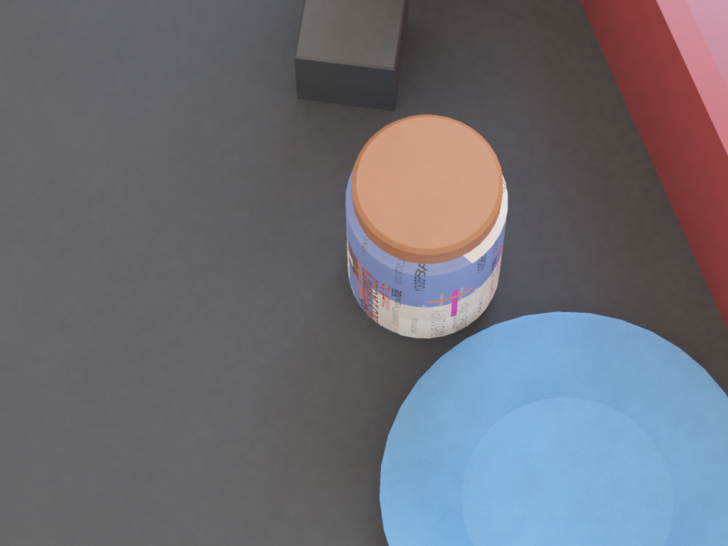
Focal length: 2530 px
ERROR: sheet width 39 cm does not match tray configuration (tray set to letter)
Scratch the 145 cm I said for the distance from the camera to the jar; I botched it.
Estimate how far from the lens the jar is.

I'd estimate 107 cm.

